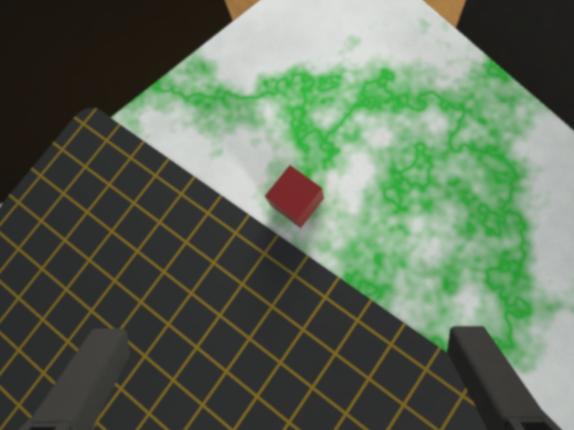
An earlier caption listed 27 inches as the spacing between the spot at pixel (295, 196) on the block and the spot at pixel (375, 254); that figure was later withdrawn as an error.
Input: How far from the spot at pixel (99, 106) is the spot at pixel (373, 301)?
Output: 23 inches
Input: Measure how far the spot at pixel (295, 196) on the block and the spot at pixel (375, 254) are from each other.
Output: 2 inches
